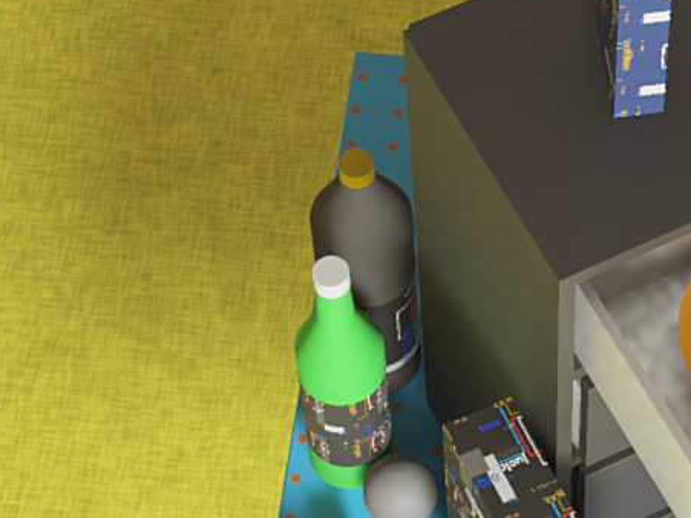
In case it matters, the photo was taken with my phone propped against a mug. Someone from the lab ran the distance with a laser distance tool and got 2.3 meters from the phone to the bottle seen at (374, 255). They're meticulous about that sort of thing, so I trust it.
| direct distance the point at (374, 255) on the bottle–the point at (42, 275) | 1.1 meters |
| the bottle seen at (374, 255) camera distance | 2.3 meters |
